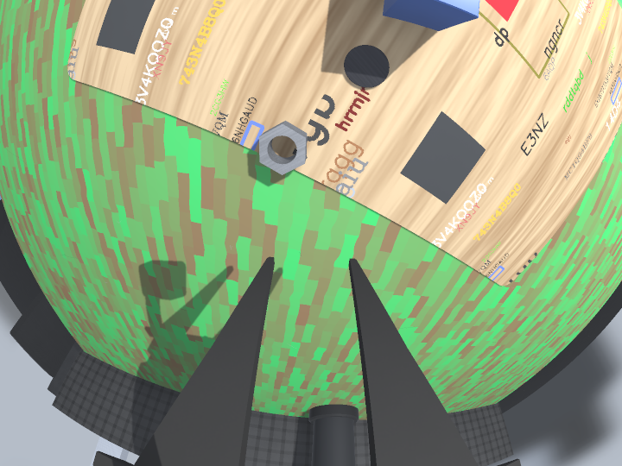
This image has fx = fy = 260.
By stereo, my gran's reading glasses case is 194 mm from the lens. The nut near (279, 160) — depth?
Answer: 144 mm
